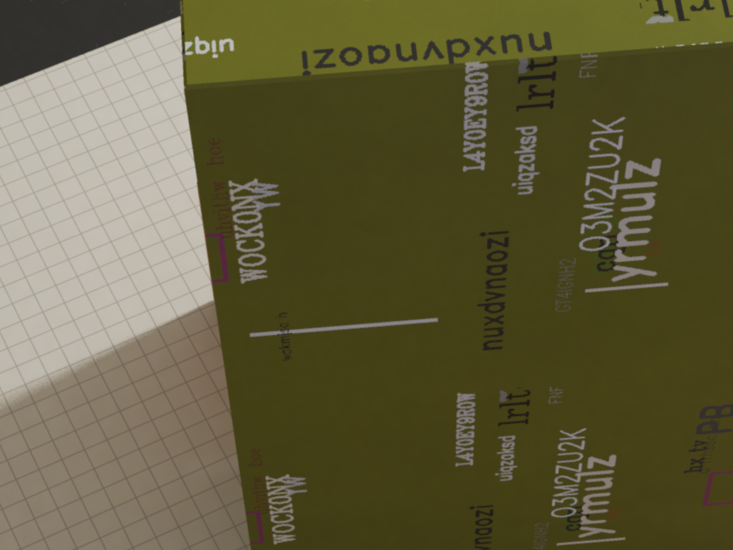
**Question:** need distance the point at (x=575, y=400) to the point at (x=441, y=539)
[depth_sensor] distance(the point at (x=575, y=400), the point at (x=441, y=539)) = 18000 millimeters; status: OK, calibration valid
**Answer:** Roughly 87 millimeters. The 18000 millimeters figure must have the wrong number or unit.

